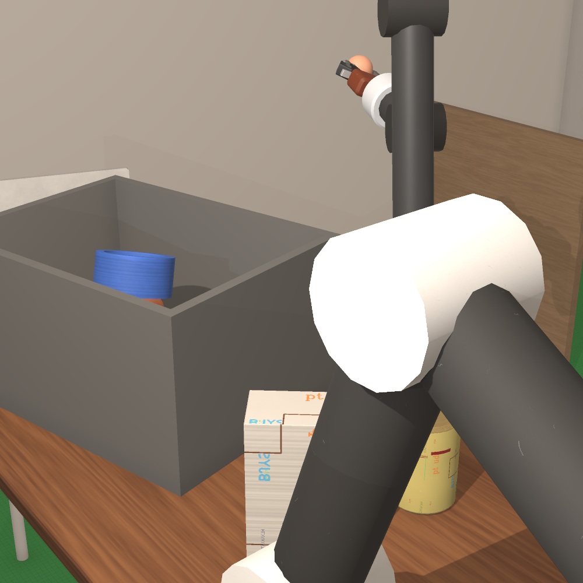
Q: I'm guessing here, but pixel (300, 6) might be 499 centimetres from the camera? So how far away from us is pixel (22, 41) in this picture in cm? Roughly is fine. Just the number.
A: 355
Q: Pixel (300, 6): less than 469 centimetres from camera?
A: Yes.
